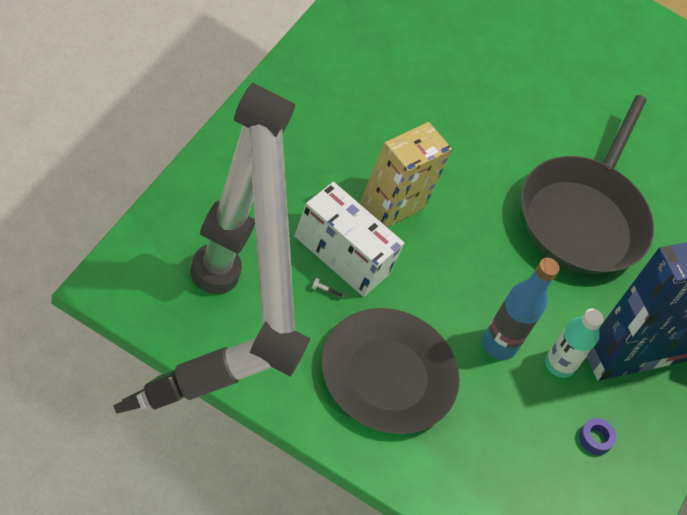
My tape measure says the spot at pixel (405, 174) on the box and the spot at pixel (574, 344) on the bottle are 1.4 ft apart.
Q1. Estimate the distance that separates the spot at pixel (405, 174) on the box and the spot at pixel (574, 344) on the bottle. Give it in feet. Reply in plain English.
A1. Using the given value, 1.4 ft.

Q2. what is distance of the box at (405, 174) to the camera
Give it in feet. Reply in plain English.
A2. 8.2 ft.

